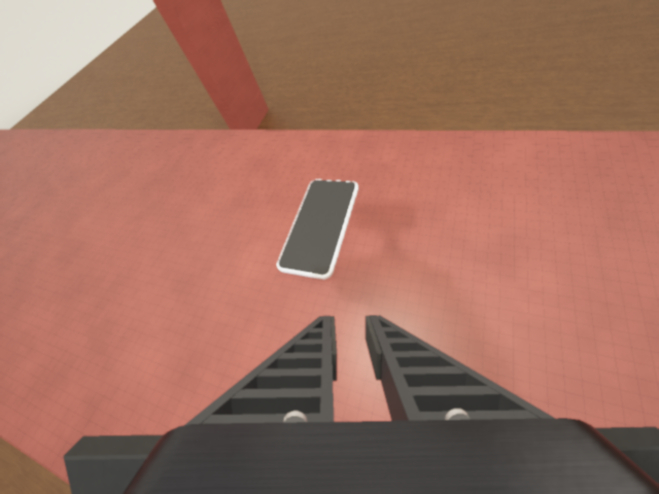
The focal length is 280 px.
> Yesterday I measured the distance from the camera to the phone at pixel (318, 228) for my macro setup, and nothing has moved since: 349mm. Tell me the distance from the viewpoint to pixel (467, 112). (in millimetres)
1672
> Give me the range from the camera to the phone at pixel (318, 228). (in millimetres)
349
